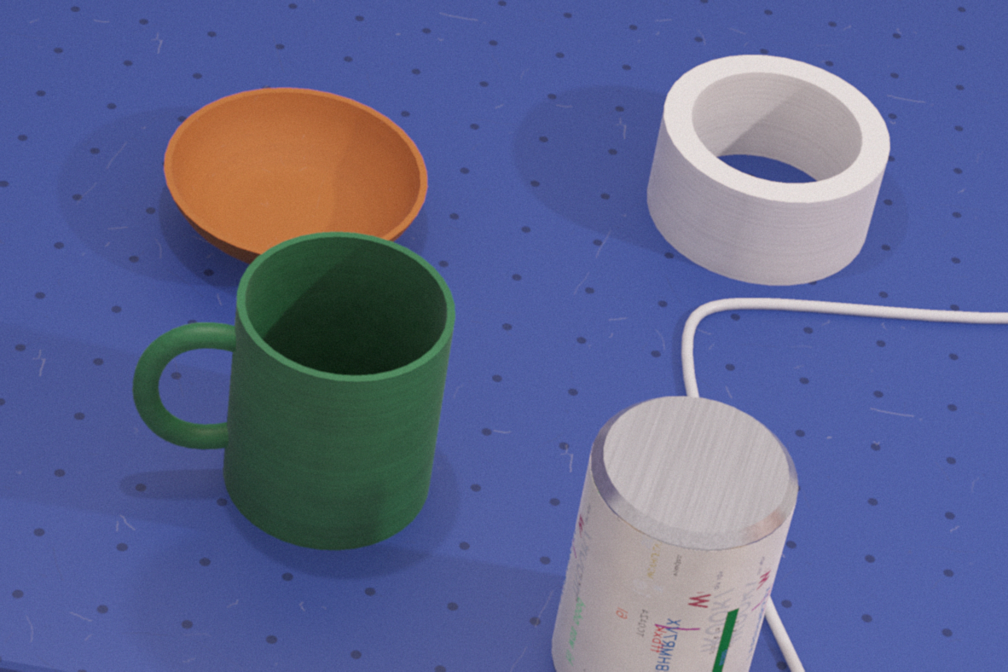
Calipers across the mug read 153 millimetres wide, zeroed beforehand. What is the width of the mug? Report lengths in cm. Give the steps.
True size = 15.3 cm (given)
No estimate is needed, so the answer is 15.3 cm.
